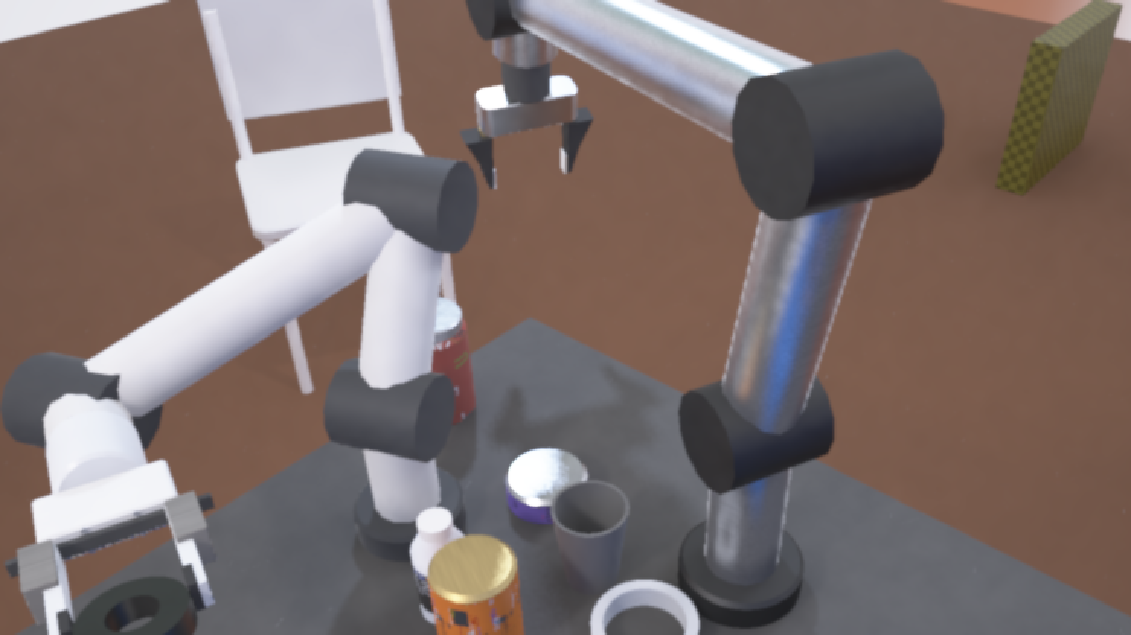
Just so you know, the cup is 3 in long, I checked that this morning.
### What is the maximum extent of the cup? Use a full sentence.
The longest visible dimension of the cup is 3 in.

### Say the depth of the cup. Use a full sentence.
The camera sees the cup at a depth of 27 in.

